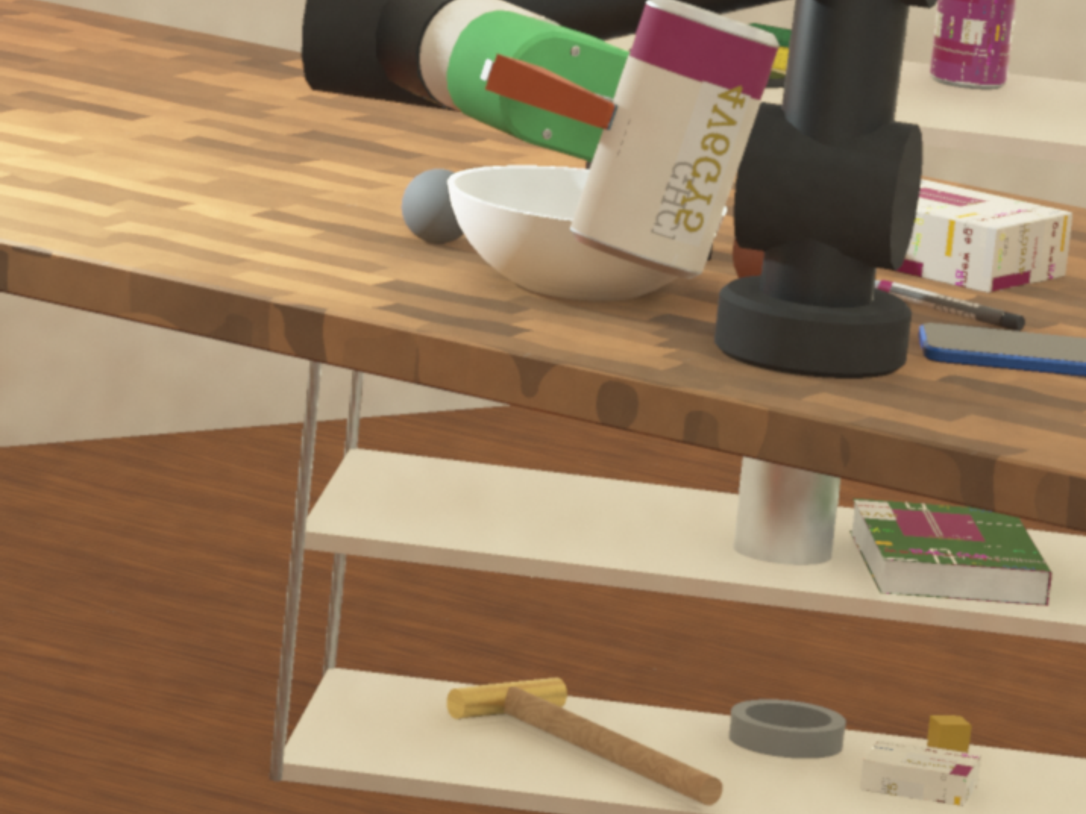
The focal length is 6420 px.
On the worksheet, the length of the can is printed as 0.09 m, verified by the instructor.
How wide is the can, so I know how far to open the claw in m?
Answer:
0.05 m
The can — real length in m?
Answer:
0.09 m
